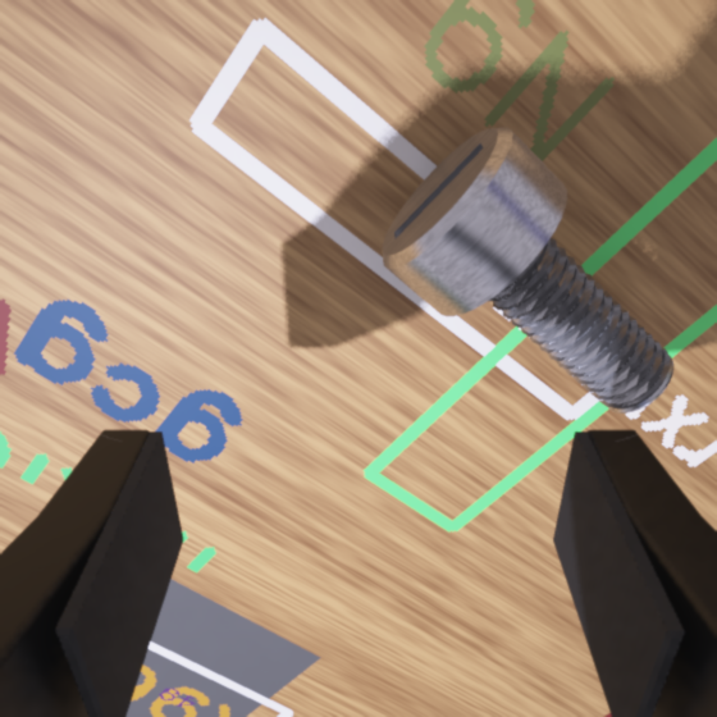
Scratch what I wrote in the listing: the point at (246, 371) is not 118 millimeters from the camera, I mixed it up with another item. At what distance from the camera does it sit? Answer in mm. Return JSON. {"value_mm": 146}
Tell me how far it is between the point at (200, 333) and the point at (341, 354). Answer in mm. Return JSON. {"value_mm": 31}
